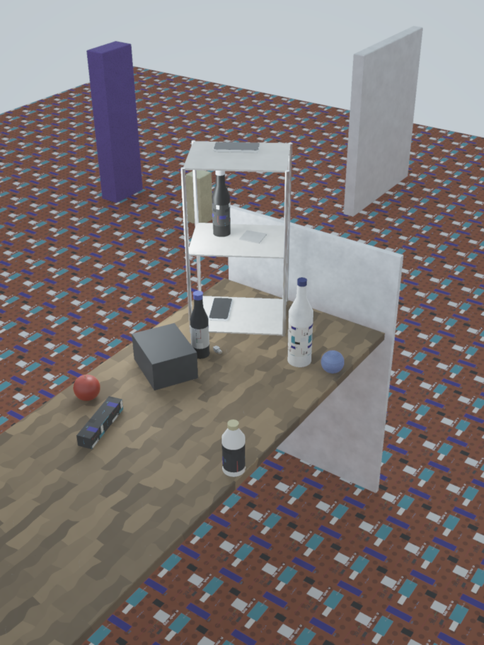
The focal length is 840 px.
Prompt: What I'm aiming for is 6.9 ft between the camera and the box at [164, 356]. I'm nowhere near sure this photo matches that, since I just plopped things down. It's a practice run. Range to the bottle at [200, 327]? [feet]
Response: 8.8 ft

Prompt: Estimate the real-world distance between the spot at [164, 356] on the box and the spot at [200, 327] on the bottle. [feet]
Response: 0.5 ft

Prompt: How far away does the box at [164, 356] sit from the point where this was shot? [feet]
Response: 8.5 ft

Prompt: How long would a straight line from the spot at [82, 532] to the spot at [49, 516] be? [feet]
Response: 0.4 ft

